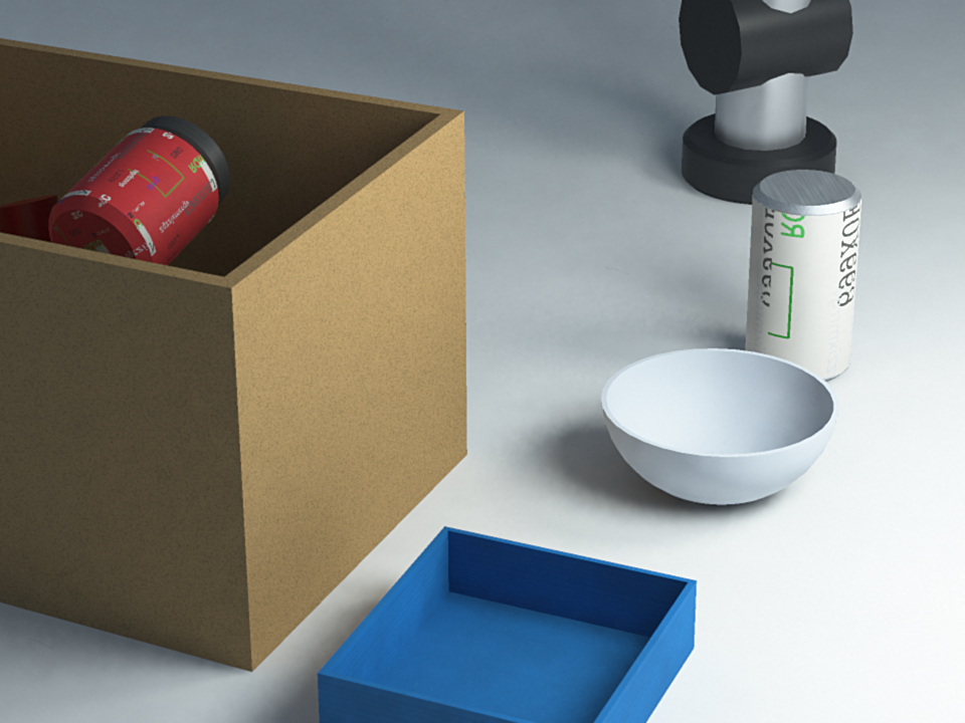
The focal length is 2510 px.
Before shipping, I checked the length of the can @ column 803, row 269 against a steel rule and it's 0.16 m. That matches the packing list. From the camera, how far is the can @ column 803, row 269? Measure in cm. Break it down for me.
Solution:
True size ≈ 16.0 cm (given)
Endpoints: (796, 362), (808, 170)
Size in the image = √((808 − 796)² + (362 − 170)²) = 192 px
Distance = focal length × true size ÷ size in the image = 2510 × 16.0 ÷ 192 = 209.2 cm
